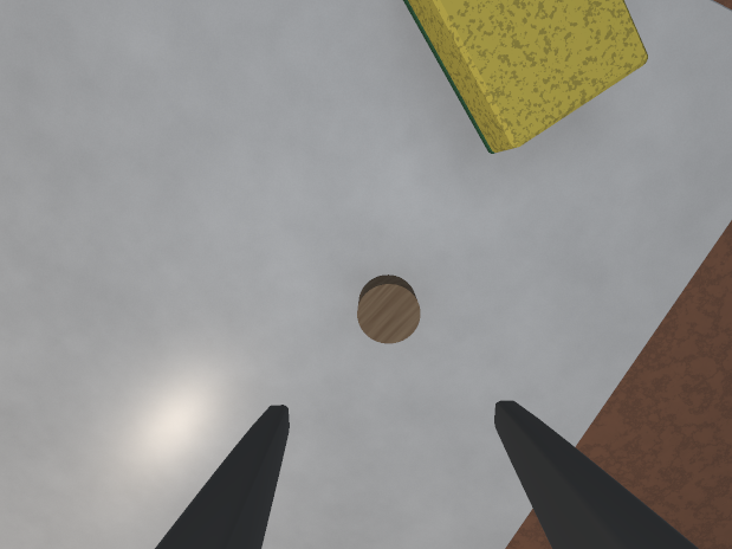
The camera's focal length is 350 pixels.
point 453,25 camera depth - 155 millimeters
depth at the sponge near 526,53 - 157 millimeters
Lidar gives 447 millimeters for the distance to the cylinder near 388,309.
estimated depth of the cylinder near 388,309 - 447 millimeters
